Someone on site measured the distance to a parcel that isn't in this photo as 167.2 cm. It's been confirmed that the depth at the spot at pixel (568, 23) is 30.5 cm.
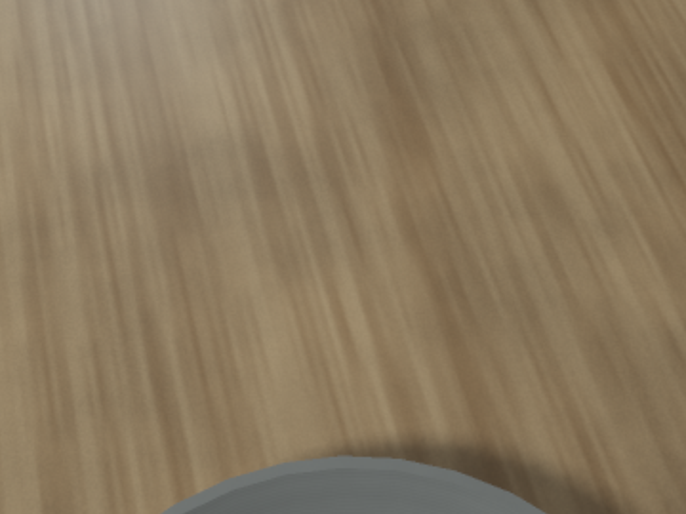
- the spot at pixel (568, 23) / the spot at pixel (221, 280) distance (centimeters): 12.4
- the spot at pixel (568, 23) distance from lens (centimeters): 30.5
